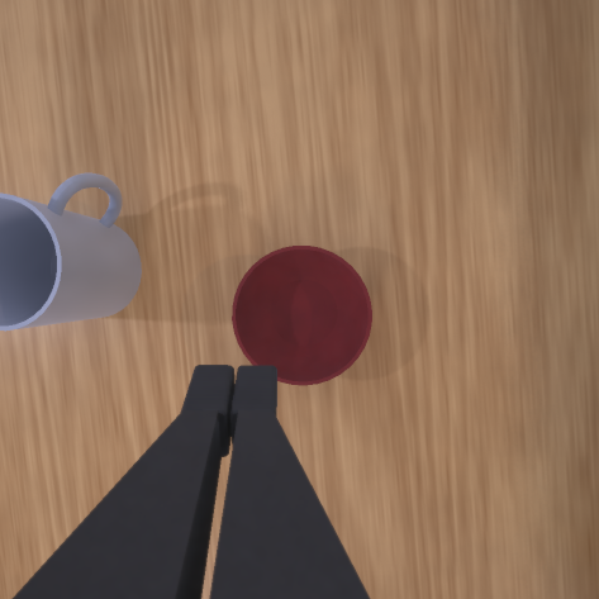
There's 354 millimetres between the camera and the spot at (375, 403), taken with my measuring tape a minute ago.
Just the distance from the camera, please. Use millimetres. 354 millimetres
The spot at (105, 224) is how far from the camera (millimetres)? approximately 336 millimetres
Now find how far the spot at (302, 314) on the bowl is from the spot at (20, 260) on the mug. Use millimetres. approximately 238 millimetres
